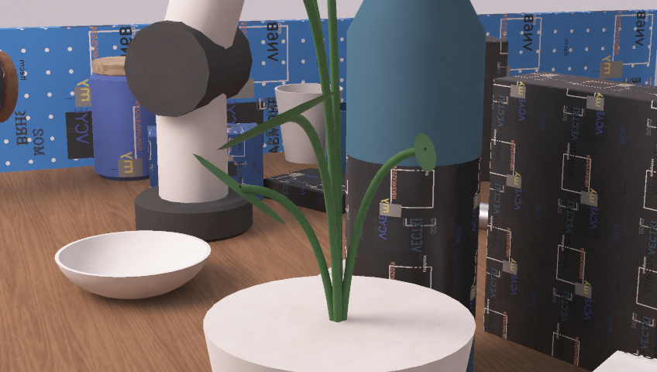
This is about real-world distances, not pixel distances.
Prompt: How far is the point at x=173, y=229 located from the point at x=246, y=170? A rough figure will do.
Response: Roughly 7 inches.

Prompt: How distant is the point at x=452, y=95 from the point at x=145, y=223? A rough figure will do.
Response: It's about 19 inches.

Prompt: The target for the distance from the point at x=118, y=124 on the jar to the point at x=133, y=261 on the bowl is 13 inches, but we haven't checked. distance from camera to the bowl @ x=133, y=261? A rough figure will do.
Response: It's about 37 inches away.

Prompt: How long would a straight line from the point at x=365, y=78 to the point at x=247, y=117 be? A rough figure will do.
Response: Looks like 33 inches.

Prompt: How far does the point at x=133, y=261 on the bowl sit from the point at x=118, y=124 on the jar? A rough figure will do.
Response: It's about 14 inches.

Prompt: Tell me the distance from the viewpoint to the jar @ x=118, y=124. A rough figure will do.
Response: It's about 49 inches away.

